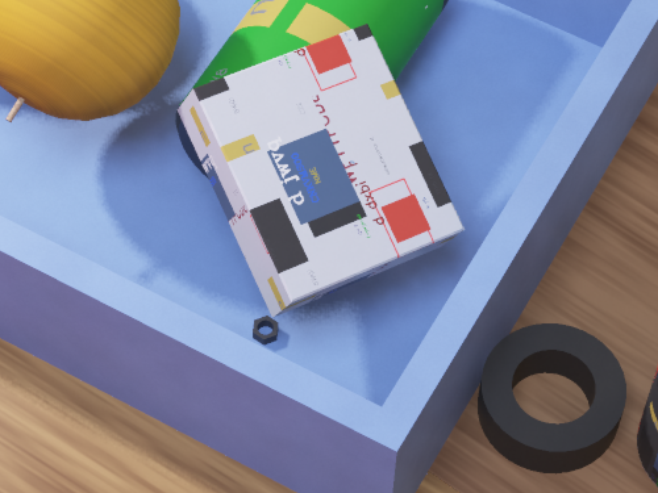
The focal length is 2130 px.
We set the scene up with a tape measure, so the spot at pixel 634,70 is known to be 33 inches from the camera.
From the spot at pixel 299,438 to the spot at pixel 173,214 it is 6 inches.
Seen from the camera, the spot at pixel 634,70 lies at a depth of 33 inches.
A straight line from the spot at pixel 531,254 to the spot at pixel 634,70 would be 4 inches long.
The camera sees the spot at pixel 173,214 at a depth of 34 inches.
